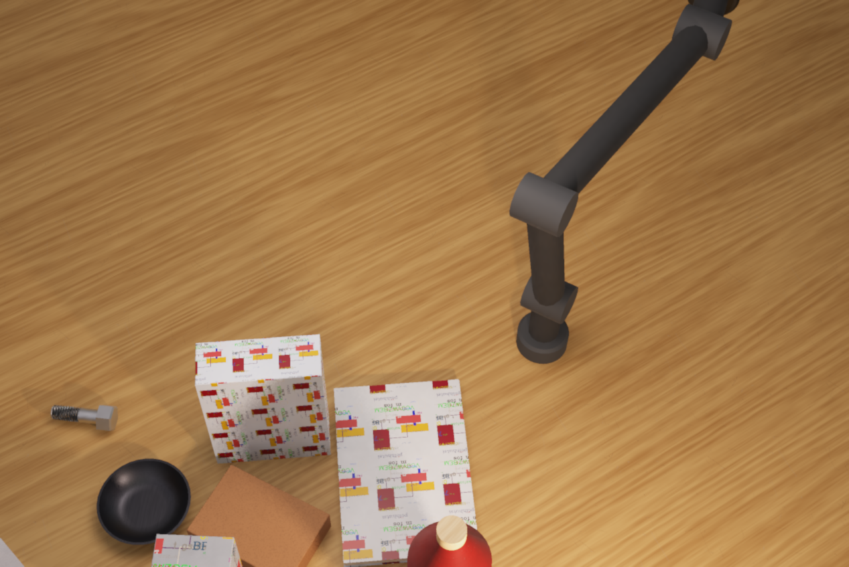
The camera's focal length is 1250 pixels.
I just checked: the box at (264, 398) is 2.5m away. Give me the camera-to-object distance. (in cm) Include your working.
Distance from the camera ≈ 250.0 cm (your figure)
No estimate is needed, so the answer is 250.0 cm.
